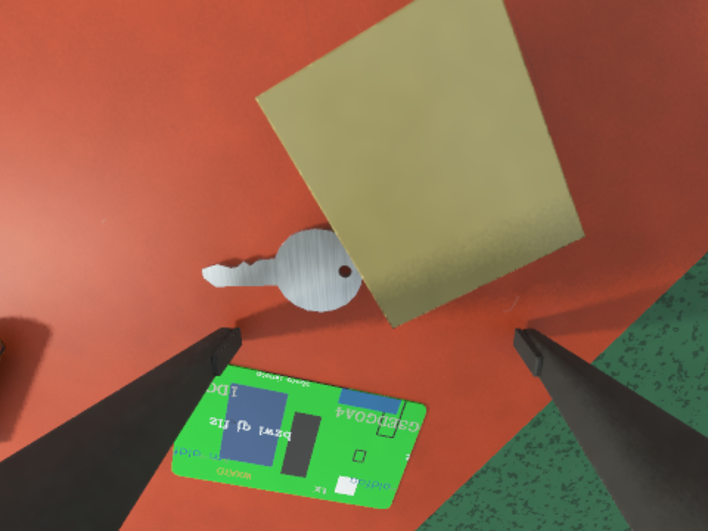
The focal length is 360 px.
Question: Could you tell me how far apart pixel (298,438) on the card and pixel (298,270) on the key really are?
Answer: About 2.7 in

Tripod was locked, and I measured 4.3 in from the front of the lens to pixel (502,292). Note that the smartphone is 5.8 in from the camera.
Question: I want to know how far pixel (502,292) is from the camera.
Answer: 4.3 in

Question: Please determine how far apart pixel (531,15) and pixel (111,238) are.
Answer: About 4.9 in

